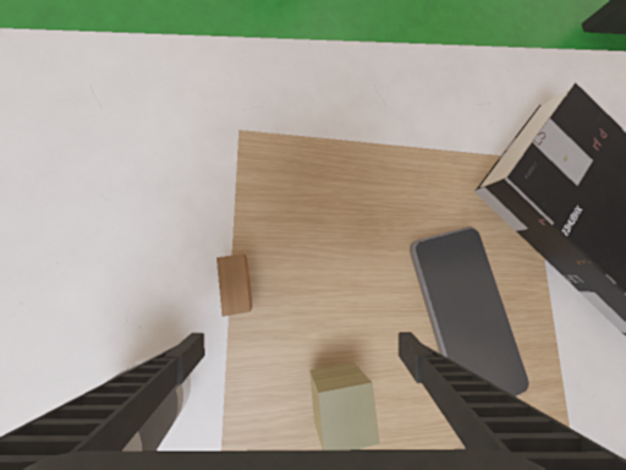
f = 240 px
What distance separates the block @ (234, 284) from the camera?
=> 16.2 cm.
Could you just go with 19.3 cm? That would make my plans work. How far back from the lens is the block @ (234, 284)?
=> 16.2 cm.
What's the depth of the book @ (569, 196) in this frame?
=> 21 cm.
